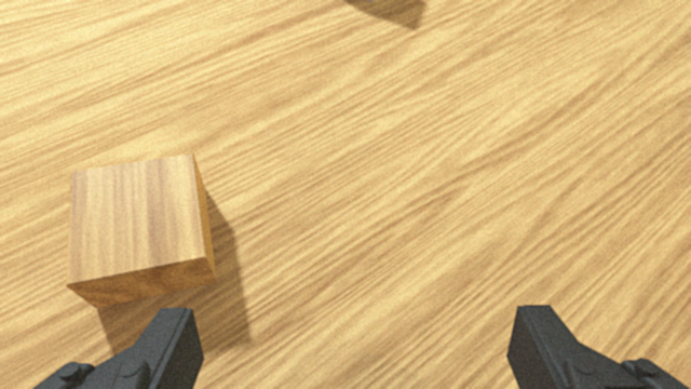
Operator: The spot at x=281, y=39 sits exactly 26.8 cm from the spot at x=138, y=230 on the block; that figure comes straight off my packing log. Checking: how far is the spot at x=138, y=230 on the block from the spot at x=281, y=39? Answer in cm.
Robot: 26.8
